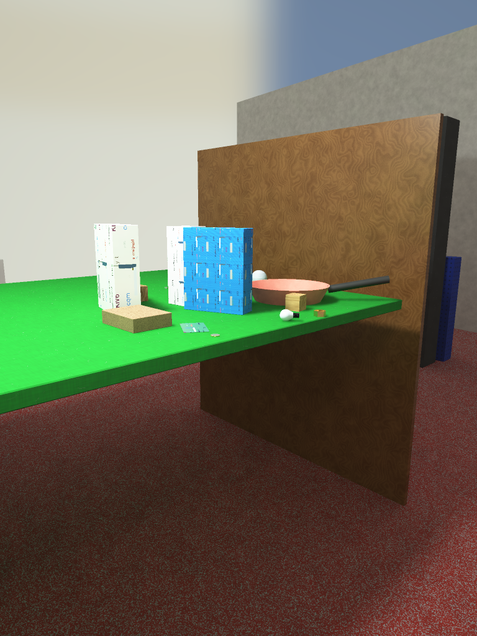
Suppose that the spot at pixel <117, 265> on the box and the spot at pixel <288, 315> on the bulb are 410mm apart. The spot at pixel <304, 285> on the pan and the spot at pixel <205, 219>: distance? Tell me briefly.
Straight line: 880mm.
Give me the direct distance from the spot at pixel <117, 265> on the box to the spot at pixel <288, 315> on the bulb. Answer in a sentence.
It comes to 410mm.
